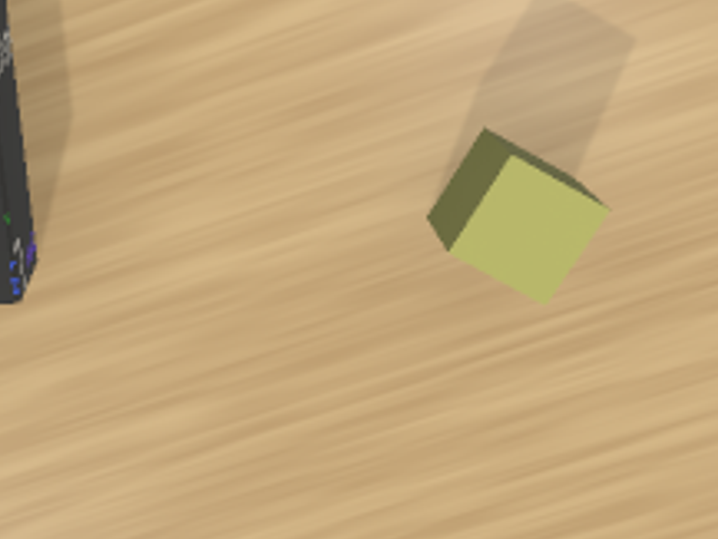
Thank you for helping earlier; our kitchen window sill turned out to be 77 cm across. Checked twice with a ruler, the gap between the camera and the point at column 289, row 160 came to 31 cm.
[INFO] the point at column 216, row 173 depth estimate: 31 cm
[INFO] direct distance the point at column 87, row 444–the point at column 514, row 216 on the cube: 14 cm
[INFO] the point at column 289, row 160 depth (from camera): 31 cm
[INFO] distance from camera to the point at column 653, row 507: 36 cm
